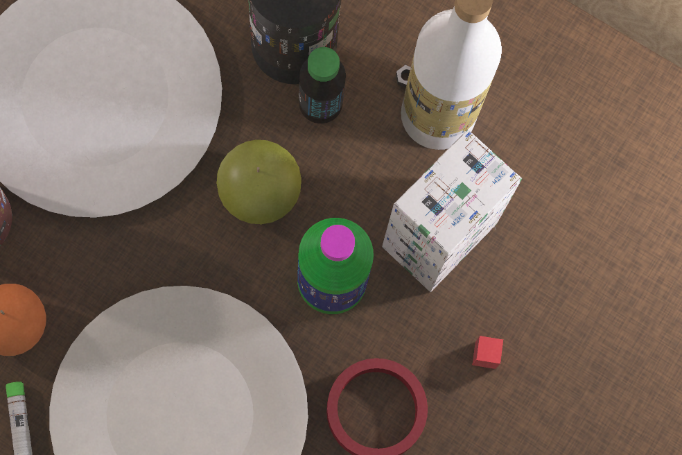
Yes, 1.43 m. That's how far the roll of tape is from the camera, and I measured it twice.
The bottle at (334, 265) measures 0.07 m across.
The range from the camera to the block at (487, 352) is 1.43 m.
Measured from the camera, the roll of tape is 1.43 m away.
